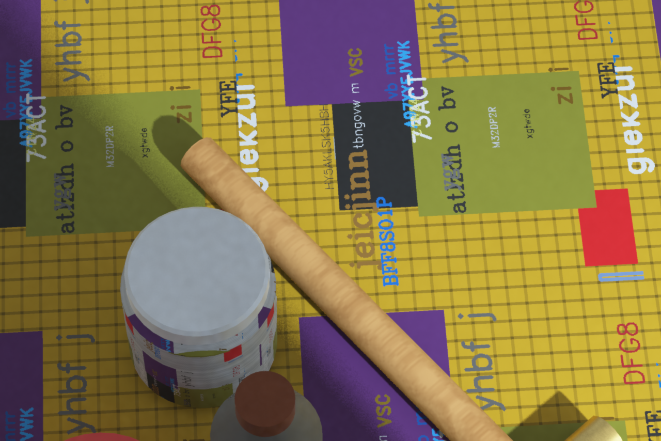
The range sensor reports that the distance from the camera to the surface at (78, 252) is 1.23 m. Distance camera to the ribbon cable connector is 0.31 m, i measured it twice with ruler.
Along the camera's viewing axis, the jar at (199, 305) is 1.12 m out.
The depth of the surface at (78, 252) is 1.23 m.
